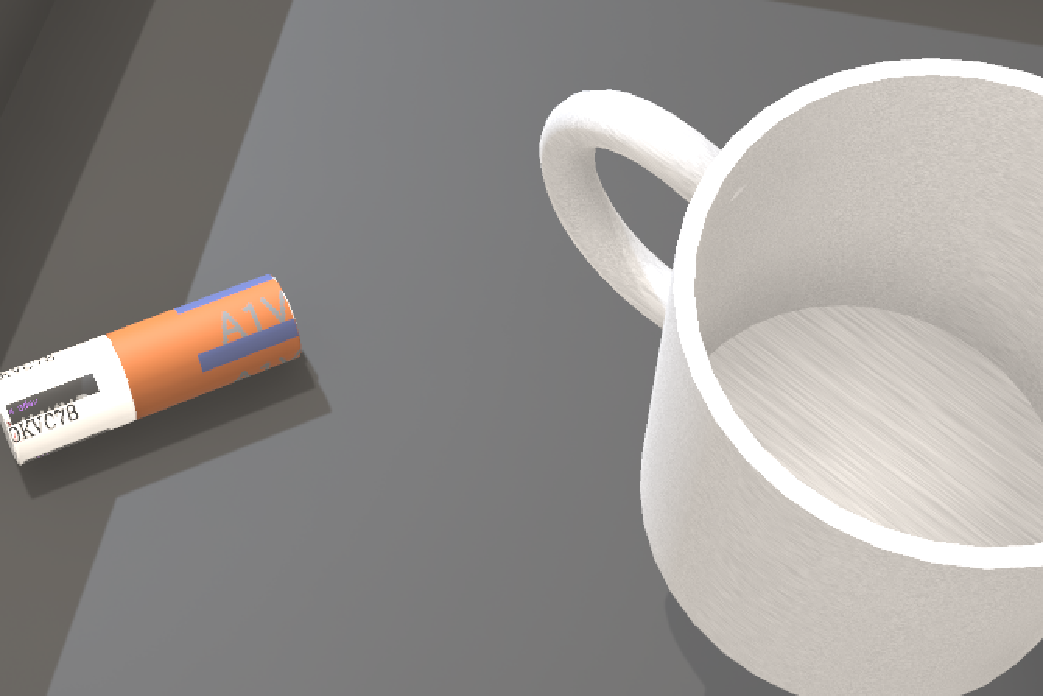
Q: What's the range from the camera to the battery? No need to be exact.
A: I'd estimate 0.4 m.
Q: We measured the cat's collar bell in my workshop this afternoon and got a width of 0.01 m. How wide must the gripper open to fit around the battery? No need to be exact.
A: I'd estimate 0.02 m.
